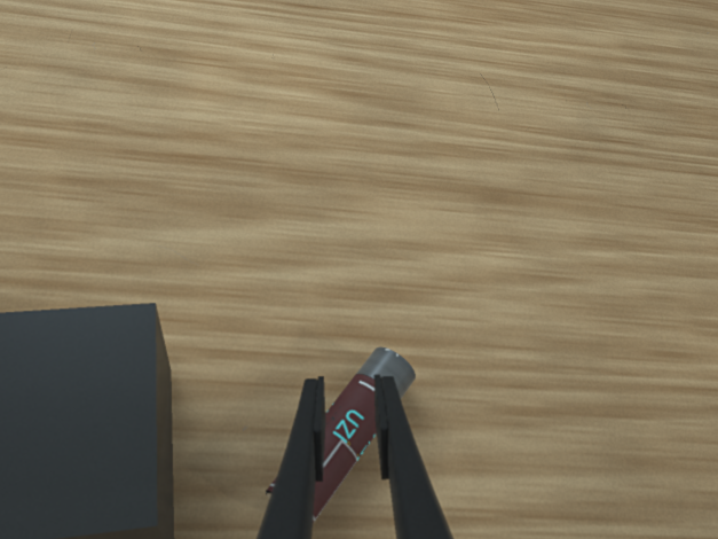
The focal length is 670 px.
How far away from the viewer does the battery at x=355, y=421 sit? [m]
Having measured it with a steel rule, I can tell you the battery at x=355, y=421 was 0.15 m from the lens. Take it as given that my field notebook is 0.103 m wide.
0.15 m
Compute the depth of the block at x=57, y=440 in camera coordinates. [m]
0.114 m
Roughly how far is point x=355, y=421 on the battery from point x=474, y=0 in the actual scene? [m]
0.171 m
